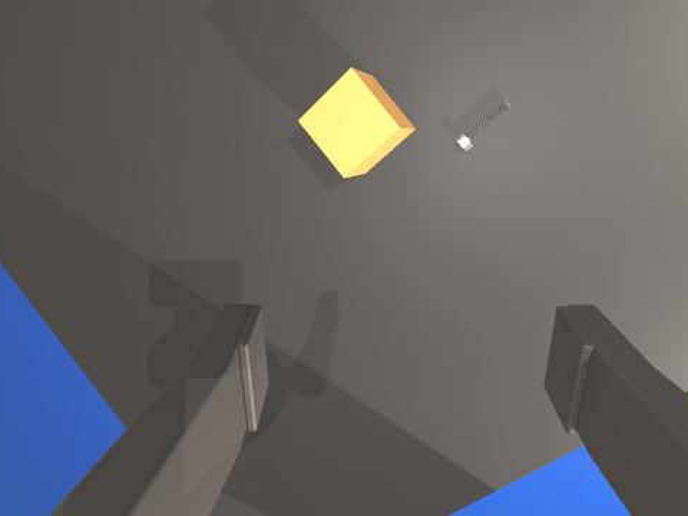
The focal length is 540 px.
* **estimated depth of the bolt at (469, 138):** 34.8 cm
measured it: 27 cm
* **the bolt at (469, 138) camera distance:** 27 cm
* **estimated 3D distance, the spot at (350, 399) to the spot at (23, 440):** 135.7 cm
